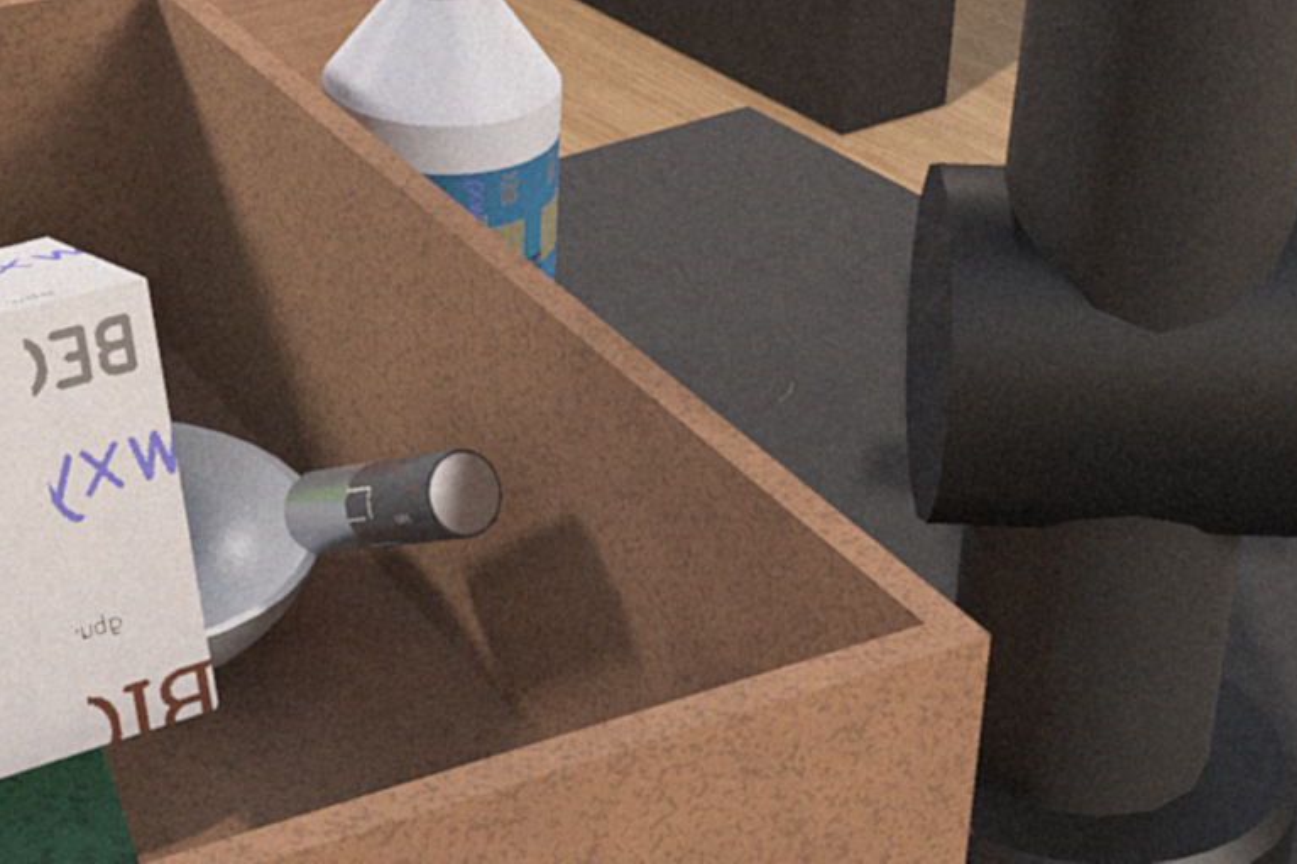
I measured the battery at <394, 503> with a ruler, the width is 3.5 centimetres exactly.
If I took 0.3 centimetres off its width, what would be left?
3.2 centimetres.
